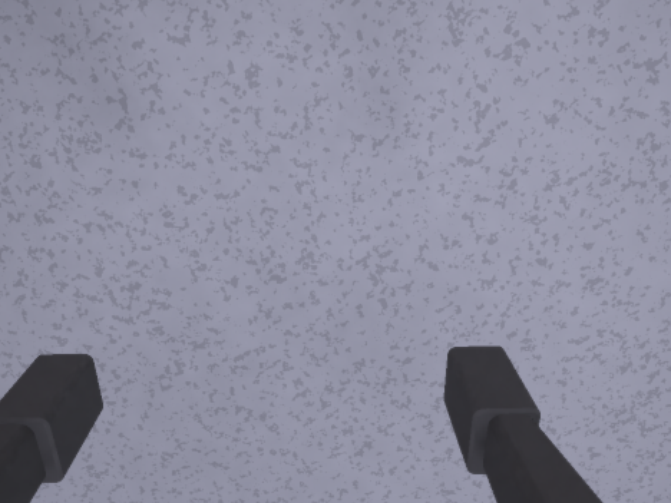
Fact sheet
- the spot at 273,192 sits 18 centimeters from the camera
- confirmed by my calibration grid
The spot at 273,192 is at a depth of 18 centimeters.
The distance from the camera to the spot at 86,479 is 22 centimeters.
